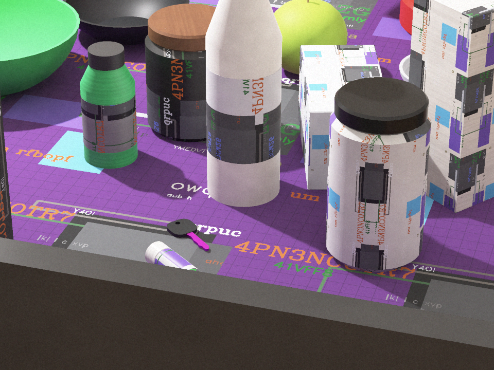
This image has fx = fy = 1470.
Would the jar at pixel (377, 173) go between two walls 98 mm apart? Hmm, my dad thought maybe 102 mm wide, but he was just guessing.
yes
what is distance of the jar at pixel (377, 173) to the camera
1065 mm
